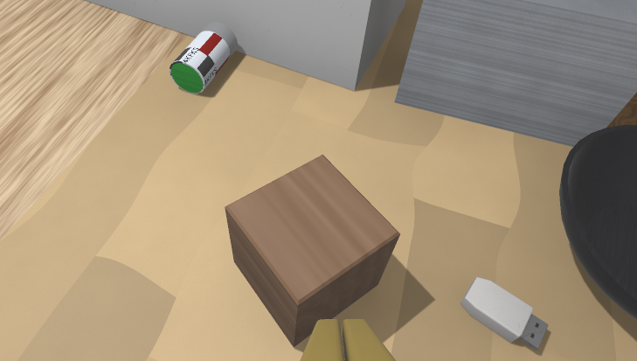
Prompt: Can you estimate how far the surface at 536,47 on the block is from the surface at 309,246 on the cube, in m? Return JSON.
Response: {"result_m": 0.179}

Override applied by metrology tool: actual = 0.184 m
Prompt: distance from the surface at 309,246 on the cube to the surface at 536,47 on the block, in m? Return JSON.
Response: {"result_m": 0.184}

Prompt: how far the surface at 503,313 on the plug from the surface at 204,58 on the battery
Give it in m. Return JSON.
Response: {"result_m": 0.236}

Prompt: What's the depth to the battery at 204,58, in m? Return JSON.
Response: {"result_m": 0.287}

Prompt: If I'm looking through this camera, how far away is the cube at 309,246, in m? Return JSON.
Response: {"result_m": 0.173}

